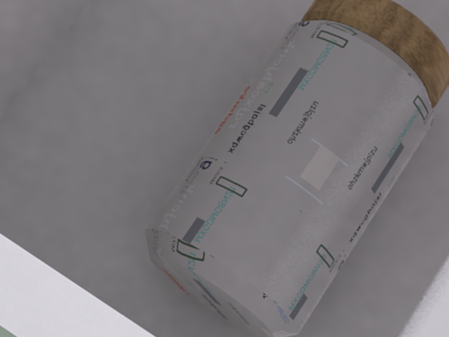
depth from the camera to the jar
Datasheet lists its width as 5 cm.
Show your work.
Real size = 5.0 cm (given)
Edge pixels: (231, 108), (378, 206)
Apparent size = √((378 - 231)² + (206 - 108)²) = 177 px
Focal length ≈ 1160 px
Distance = focal length · real size / apparent size = 1160 · 5.0 / 177 = 32.8 cm
